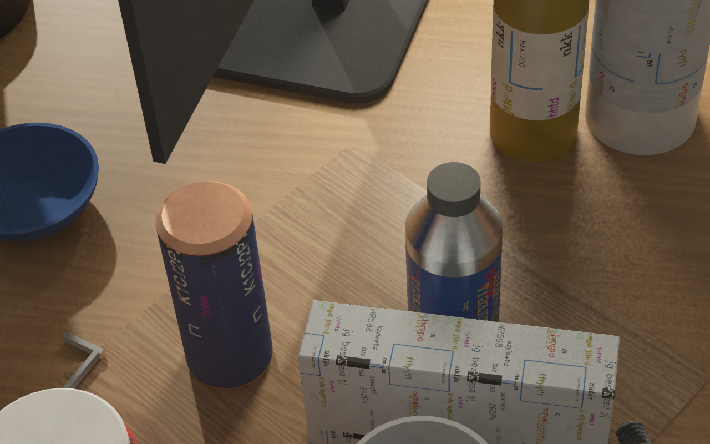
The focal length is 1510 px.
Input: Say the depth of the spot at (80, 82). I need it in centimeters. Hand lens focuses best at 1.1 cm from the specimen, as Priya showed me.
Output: 108.8 cm
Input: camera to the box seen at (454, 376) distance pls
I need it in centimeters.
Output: 79.4 cm
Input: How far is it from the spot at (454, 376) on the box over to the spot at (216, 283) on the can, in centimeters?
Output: 14 cm
